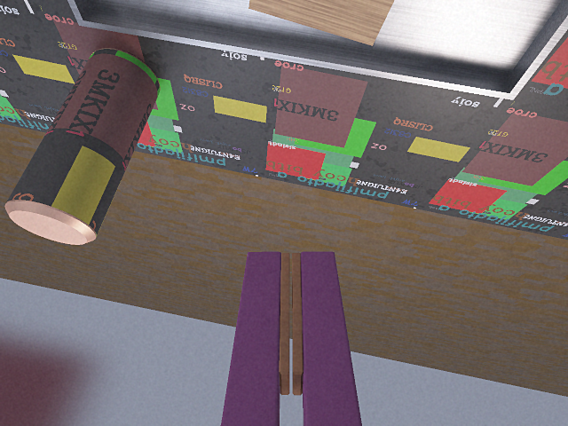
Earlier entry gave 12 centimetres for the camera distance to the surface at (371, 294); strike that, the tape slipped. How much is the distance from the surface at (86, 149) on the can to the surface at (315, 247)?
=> approx. 196 centimetres
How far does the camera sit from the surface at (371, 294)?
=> approx. 268 centimetres
